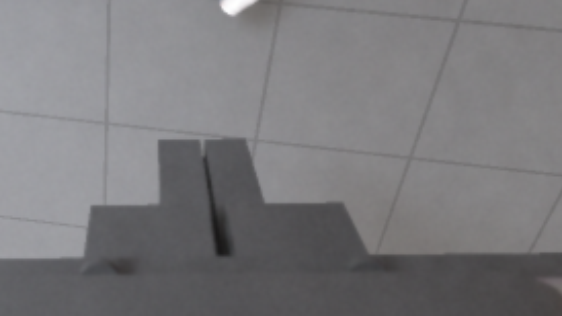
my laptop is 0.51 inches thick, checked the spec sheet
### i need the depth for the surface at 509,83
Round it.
7 inches or so.

